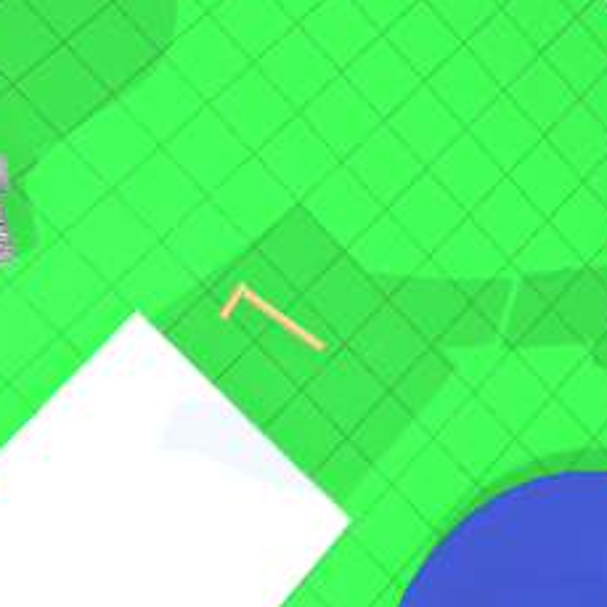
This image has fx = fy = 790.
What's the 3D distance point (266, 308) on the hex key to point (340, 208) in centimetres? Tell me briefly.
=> I'd say 5.4cm.
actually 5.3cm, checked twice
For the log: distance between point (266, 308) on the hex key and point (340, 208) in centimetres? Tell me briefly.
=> From what you told me, 5.3cm.
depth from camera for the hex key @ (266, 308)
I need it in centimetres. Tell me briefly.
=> That's 30.1cm.
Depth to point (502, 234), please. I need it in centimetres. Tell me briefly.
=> Depth: 34.6cm.
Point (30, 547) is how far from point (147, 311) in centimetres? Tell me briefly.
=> I get 12cm.
